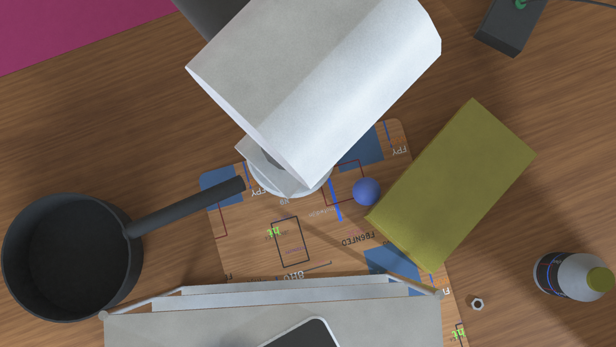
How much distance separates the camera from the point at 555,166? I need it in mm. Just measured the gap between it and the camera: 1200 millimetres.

1200 millimetres

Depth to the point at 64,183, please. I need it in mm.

about 1196 millimetres

